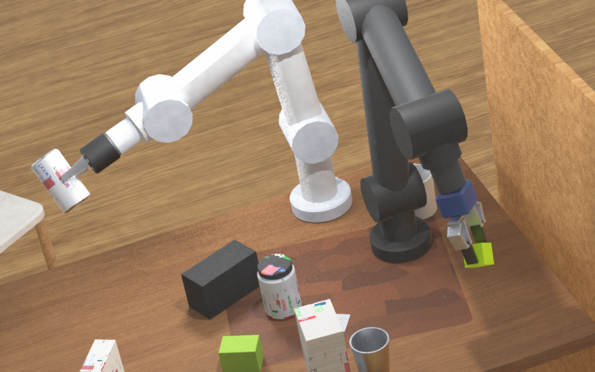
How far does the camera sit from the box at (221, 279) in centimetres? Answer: 330 cm.
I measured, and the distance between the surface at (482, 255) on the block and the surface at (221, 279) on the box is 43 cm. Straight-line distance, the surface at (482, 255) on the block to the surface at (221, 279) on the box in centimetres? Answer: 43 cm.
